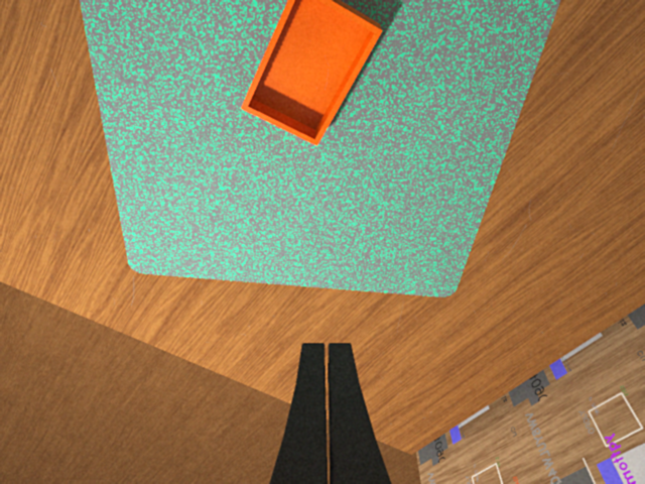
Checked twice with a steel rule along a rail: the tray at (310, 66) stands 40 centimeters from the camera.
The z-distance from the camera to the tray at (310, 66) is 40 centimeters.
